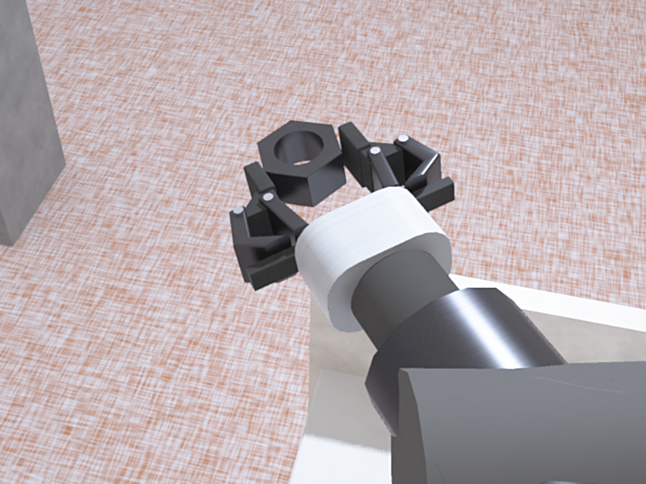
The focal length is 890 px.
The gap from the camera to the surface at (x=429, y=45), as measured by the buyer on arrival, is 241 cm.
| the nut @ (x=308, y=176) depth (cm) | 46 |
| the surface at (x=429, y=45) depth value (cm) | 241 |
